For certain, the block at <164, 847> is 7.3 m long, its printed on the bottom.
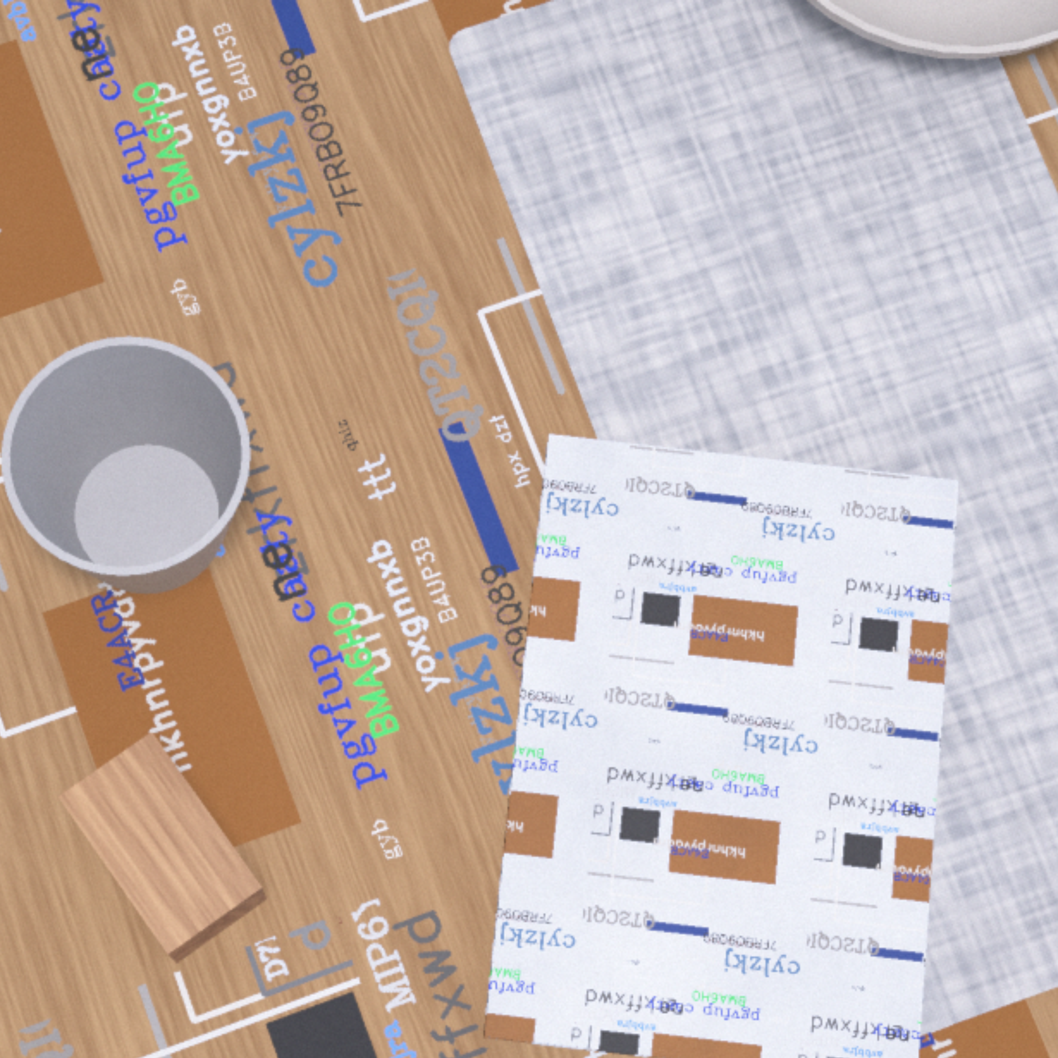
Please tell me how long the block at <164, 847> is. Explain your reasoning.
7.3 m can't be right, so I'll go by the picture.
Depth ≈ 82.3 cm
Endpoints: (105, 763), (221, 930)
Apparent size = sqrt((221 - 105)^2 + (930 - 763)^2) = 203 px
Focal length ≈ 2300 px
Real size = depth * apparent size / focal length = 82.3 * 203 / 2300 = 7.3 cm
